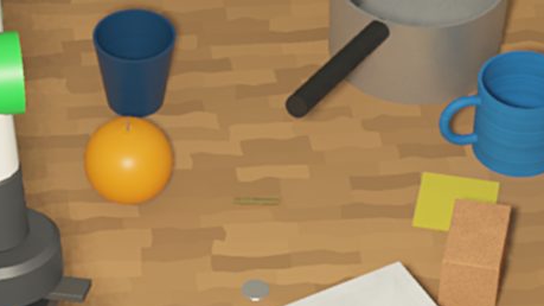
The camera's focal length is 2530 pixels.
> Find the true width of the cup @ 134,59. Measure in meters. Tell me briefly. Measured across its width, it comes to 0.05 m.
According to the information above, 0.05 m.
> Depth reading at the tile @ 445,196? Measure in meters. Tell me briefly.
The camera is 1.65 m from the tile @ 445,196.
